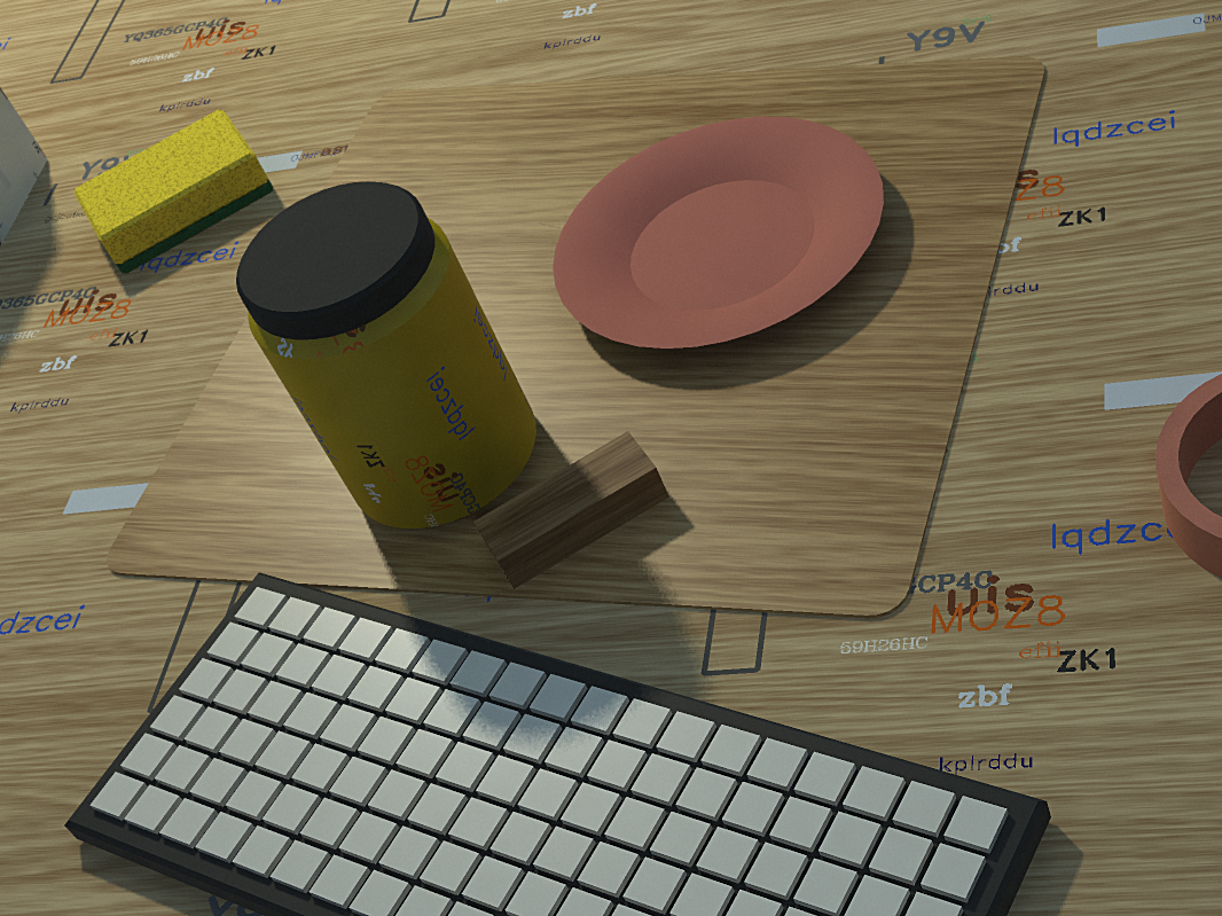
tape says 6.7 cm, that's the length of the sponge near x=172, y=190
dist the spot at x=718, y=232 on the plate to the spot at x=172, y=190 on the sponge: 23.1 cm
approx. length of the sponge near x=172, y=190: 6.7 cm
